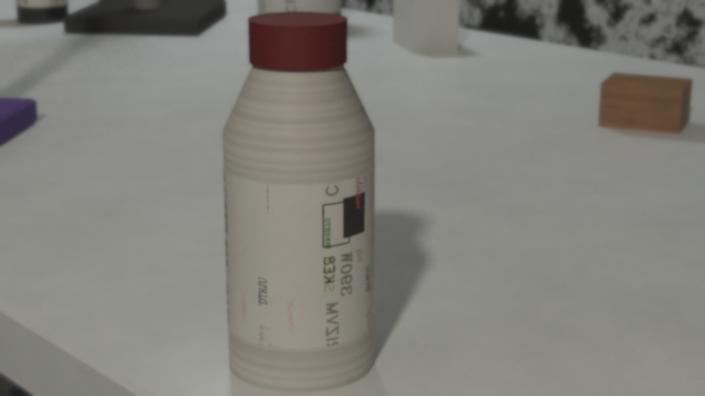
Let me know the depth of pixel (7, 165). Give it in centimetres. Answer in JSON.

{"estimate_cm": 64.2}

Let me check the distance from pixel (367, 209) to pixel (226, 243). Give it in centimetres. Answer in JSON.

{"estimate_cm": 4.6}

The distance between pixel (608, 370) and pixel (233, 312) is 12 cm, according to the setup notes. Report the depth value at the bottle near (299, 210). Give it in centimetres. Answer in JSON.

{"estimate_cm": 36.4}

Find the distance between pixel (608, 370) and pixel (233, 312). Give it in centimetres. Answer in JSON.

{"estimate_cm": 12}

